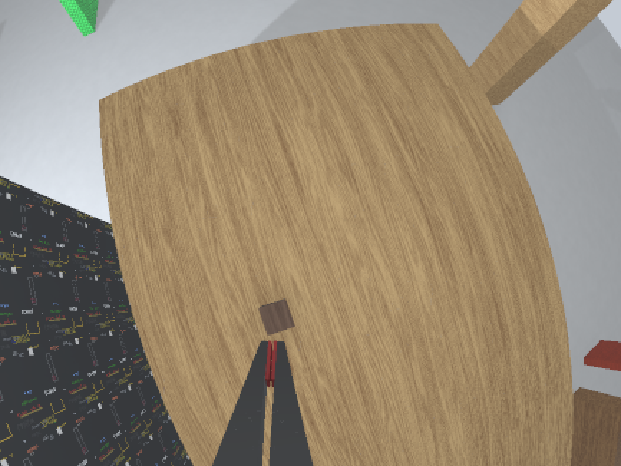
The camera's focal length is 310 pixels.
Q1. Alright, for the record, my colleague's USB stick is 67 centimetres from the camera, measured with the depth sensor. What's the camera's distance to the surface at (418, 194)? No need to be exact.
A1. ~42 centimetres.

